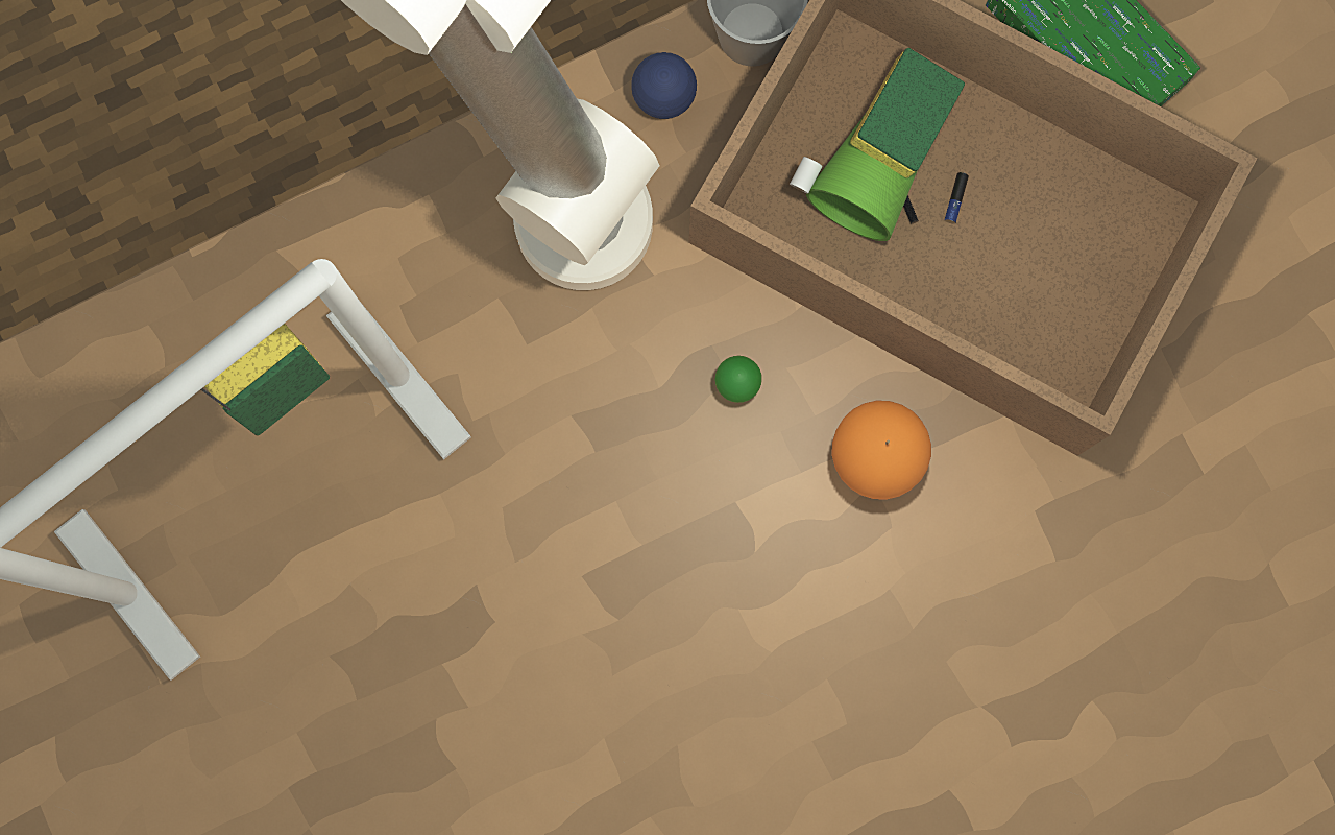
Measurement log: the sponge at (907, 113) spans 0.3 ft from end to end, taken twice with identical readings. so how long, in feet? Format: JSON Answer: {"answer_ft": 0.3}
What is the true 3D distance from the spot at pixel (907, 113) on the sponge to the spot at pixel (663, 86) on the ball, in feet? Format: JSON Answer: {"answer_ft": 0.7}
